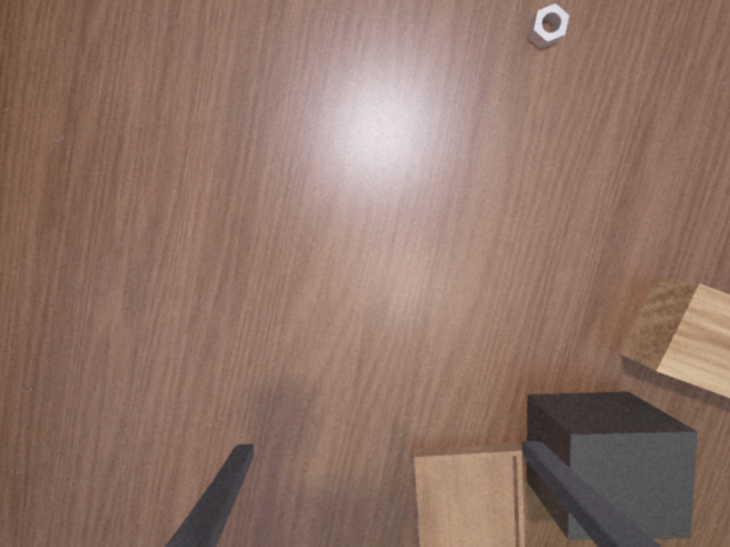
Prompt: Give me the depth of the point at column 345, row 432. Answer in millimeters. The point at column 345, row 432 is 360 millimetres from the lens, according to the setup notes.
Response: 360 millimetres

